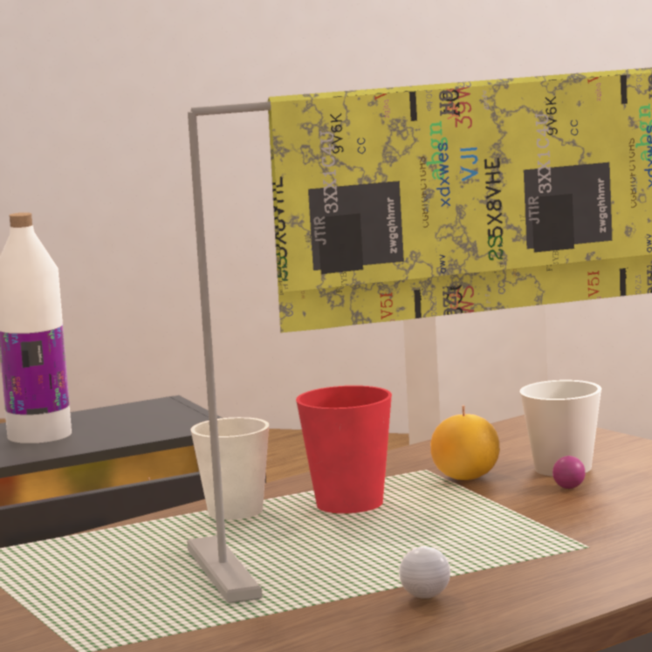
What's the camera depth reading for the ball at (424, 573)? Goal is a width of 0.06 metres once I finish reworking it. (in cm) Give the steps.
Actual size ≈ 4.2 cm
Opposite edges: (399, 572), (449, 572)
Apparent size = 449 − 399 = 50 px
Focal length ≈ 2430 px
Depth = focal length × actual size ÷ apparent size = 2430 × 4.2 ÷ 50 = 204.1 cm
